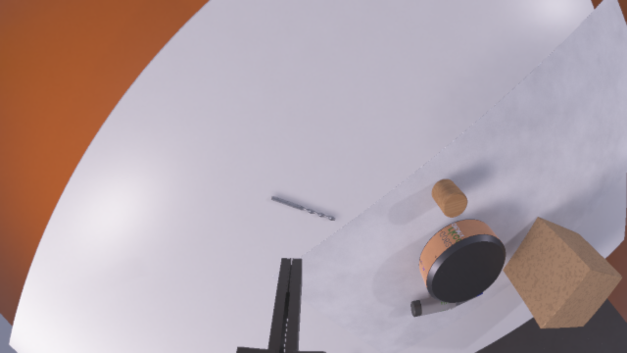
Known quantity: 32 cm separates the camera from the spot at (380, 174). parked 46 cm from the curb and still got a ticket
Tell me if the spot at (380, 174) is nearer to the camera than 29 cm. No.
